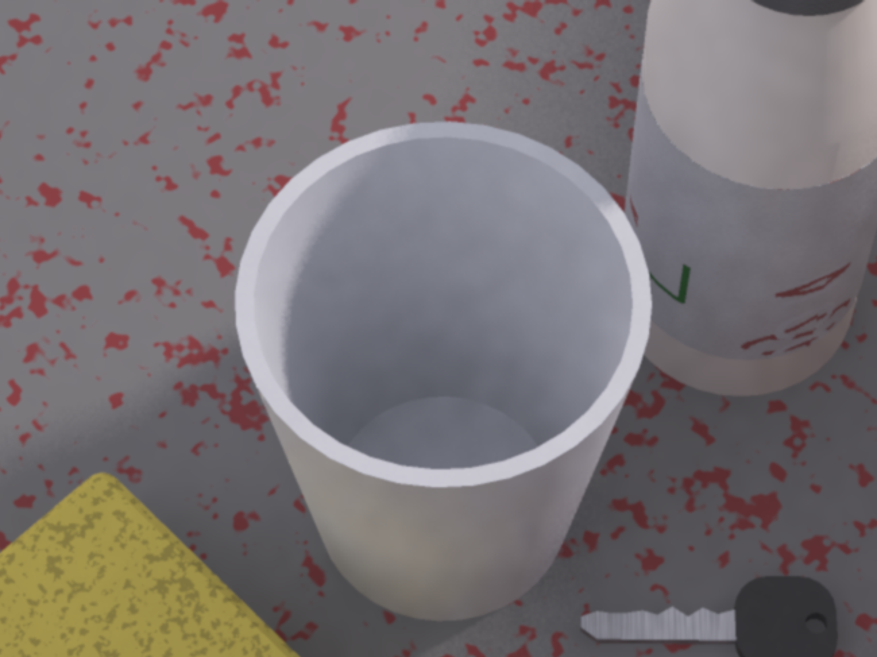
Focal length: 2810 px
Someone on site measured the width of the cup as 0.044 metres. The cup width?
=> 0.044 metres
